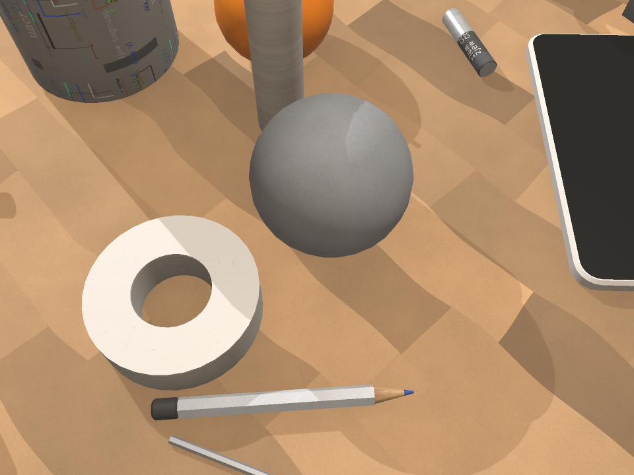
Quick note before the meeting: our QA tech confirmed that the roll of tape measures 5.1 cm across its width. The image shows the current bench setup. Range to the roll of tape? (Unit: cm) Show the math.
Real size ≈ 5.1 cm (from the question)
Endpoints: (107, 359), (244, 243)
Size in the image = √((244 − 107)² + (359 − 243)²) = 180 px
Focal length ≈ 620 px
Distance = focal length × real size / size in the image = 620 × 5.1 / 180 = 17.6 cm
